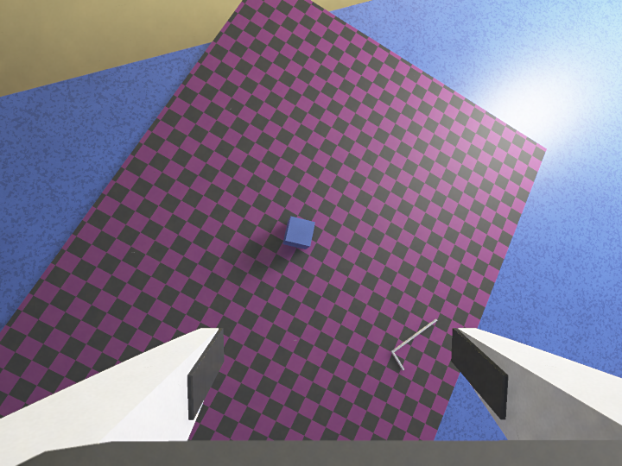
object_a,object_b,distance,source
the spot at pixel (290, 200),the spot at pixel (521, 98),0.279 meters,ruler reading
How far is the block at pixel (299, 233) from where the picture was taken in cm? 29.7 cm from the camera.
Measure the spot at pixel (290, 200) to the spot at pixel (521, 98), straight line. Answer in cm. I'll go with the given 27.9 cm.
